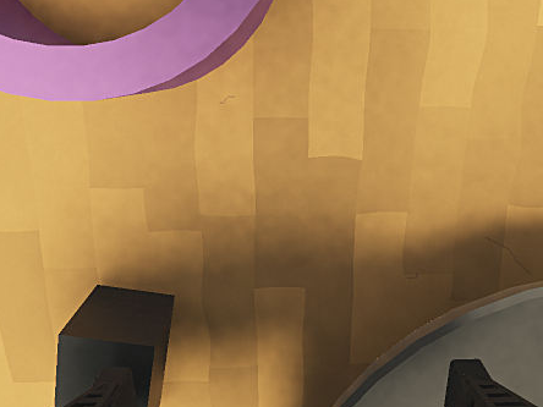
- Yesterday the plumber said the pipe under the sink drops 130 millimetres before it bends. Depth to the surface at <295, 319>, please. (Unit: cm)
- 16.5cm, roughly.
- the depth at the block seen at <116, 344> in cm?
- It's 13cm away.
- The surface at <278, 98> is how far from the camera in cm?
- Estimated at 14.3cm.
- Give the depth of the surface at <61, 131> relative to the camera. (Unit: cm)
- The depth is 14.4cm.
